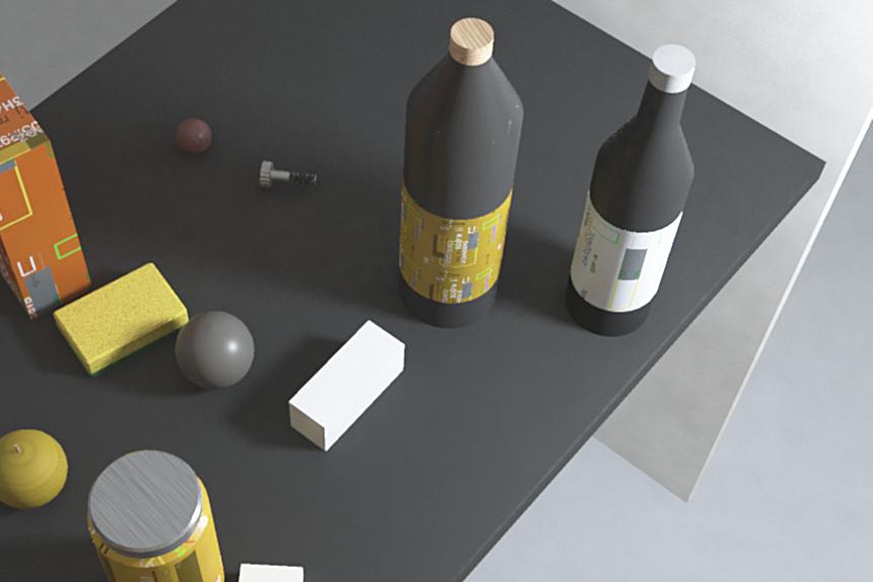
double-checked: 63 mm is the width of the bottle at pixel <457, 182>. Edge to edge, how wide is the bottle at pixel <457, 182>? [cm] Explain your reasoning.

Real span = 6.3 cm (as stated)
There's nothing to calculate: the width is 6.3 cm.
